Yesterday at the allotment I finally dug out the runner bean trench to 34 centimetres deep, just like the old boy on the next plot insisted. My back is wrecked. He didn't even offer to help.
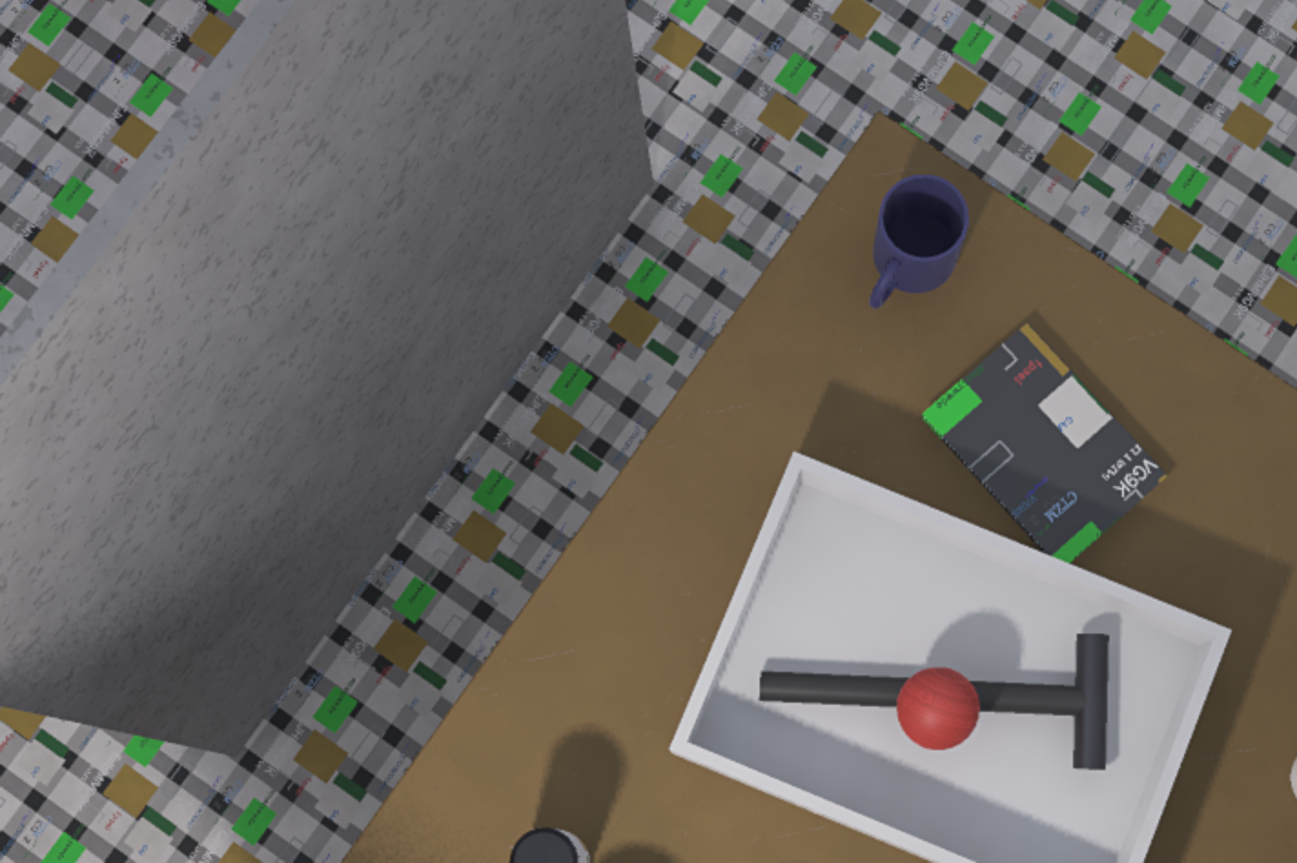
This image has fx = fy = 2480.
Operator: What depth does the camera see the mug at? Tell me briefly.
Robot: The mug is at a depth of 212 centimetres.
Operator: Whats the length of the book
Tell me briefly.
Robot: The true length of the book, not its pixel size, is 17 centimetres.
